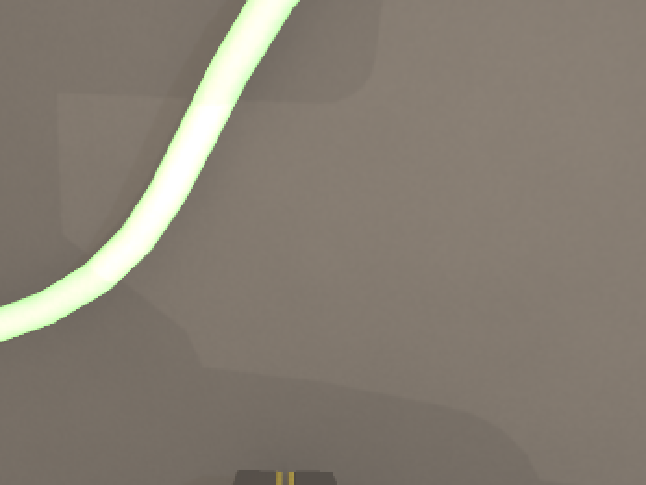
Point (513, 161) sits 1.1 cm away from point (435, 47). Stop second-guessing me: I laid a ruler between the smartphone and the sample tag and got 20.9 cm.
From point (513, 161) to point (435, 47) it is 1.1 cm.
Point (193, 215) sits 6.9 cm from the camera.
